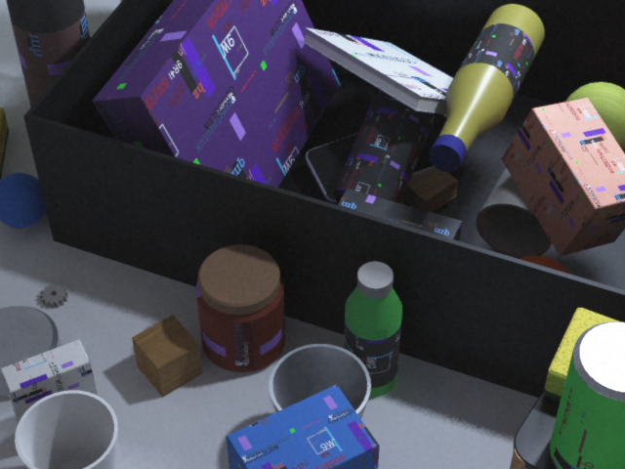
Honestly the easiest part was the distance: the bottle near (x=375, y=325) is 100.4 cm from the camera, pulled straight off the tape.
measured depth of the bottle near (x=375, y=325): 100.4 cm
